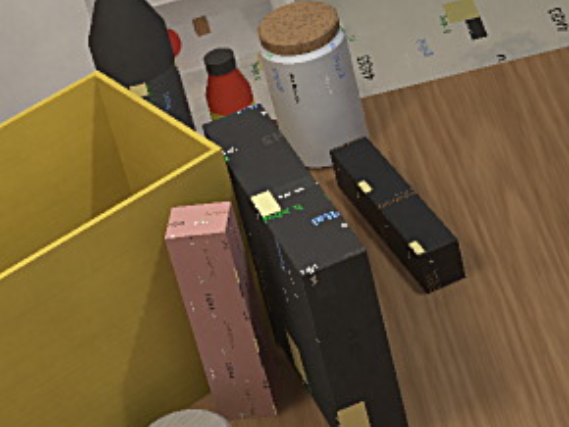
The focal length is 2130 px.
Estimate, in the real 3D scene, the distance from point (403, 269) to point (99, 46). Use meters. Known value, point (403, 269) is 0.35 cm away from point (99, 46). 0.35 cm can't be right. It looks like about 0.35 m.
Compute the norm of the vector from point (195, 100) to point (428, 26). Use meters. 0.43 m
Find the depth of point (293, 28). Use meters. 2.03 m
